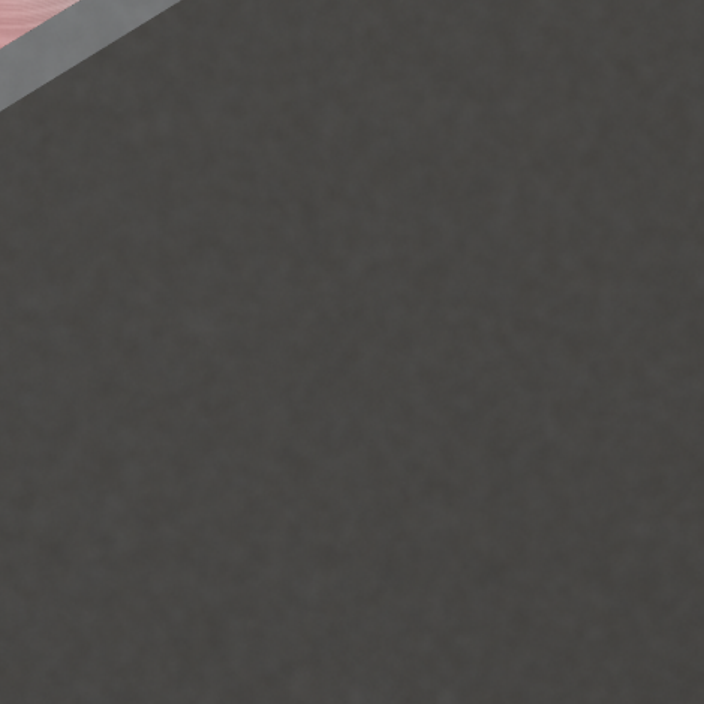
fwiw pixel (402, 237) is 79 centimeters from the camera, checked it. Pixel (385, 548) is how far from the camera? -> 81.9 centimeters
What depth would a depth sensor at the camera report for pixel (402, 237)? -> 79 centimeters
